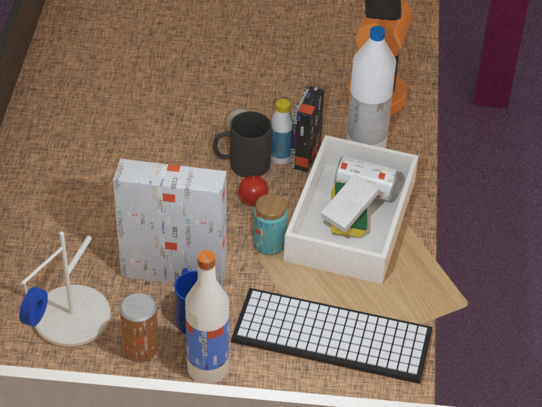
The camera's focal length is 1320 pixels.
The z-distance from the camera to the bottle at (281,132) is 2.74 meters.
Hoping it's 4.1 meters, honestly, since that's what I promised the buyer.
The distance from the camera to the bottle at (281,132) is 2.74 meters.
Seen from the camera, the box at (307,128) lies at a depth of 2.7 meters.
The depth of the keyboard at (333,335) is 2.46 meters.
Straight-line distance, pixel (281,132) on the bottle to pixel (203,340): 0.6 meters.
